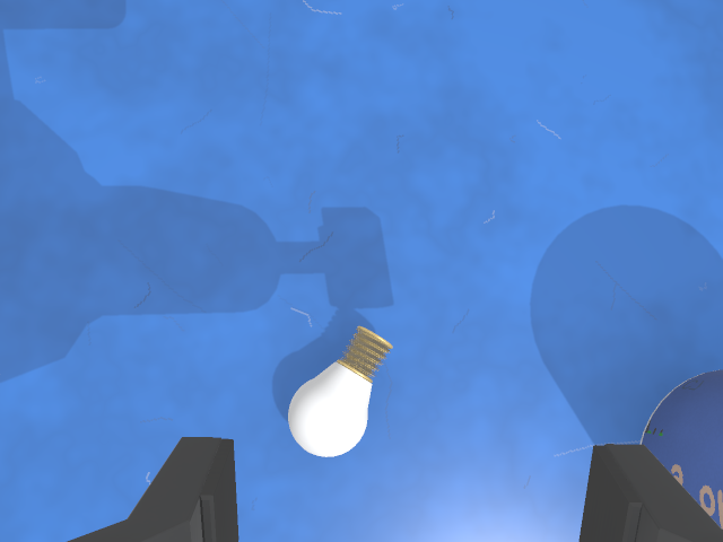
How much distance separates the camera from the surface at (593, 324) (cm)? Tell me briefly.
That's 22.2 cm.
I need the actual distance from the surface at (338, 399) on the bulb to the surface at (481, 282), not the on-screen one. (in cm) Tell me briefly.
Roughly 7 cm in a straight line.
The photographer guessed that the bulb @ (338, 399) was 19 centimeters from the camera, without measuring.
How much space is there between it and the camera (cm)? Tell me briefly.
Depth: 18.6 cm.
